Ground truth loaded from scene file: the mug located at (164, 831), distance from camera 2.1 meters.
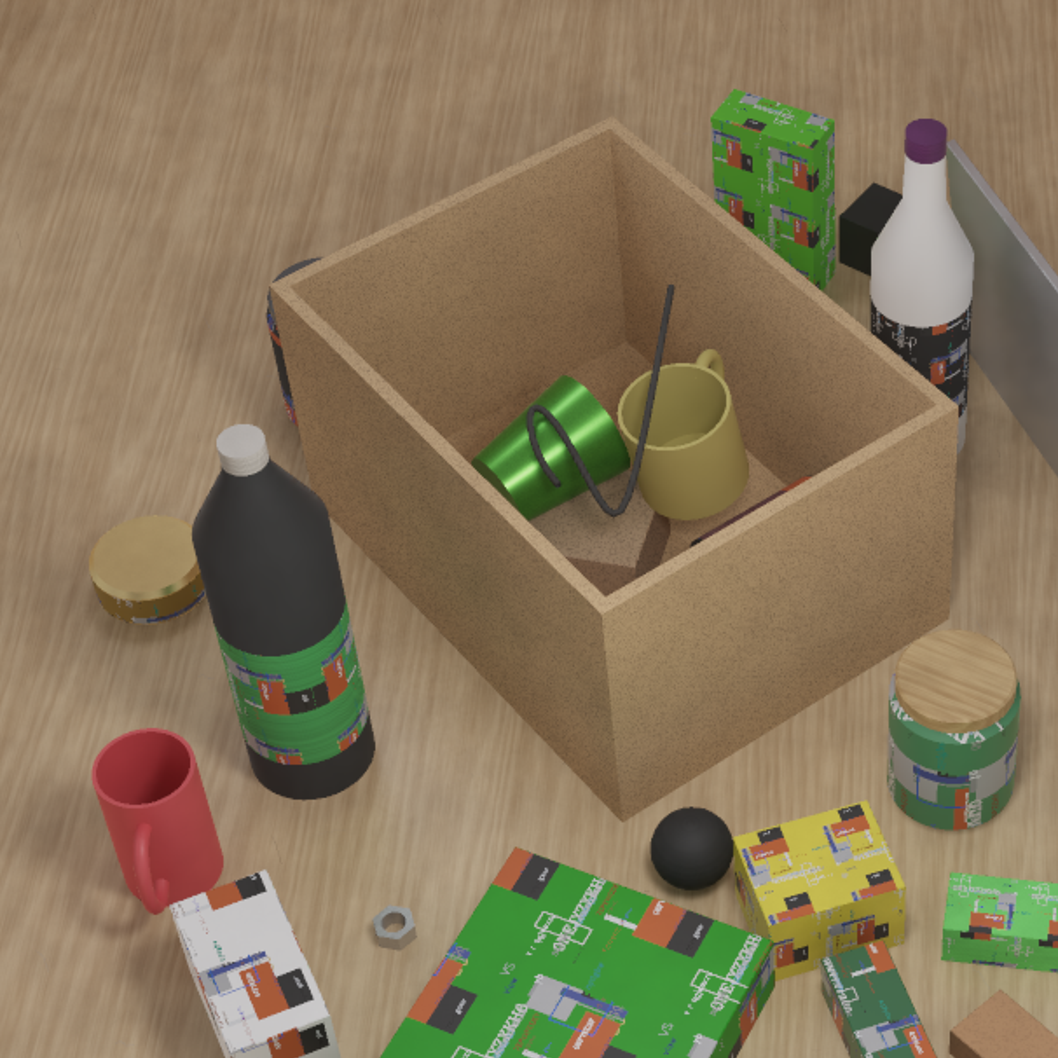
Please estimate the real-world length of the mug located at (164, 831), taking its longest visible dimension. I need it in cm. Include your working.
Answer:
Distance from the camera = 210.0 cm (given)
Endpoints: (130, 731), (186, 898)
Size in the image = √((186 - 130)² + (898 - 731)²) = 176 px
Focal length ≈ 2770 px
True size = distance from the camera · size in the image / focal length = 210.0 · 176 / 2770 = 13.3 cm
